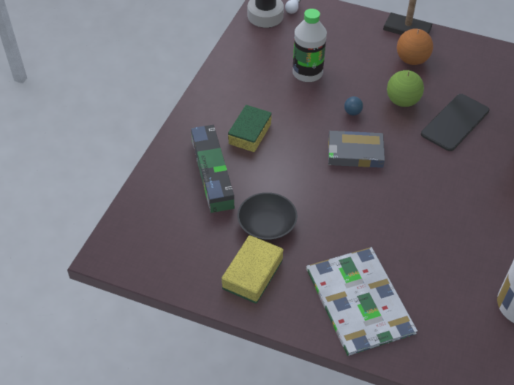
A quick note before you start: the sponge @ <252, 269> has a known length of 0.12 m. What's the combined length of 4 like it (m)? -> 0.48 m.
